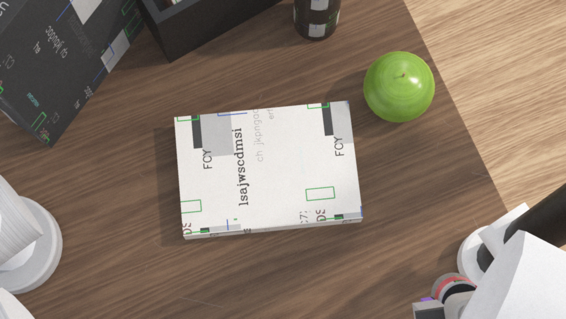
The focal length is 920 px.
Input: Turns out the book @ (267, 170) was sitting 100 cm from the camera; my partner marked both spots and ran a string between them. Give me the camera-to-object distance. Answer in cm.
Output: 100 cm
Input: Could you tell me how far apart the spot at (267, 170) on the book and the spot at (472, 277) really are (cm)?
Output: 24.5 cm
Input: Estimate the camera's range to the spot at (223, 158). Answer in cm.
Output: 100.3 cm
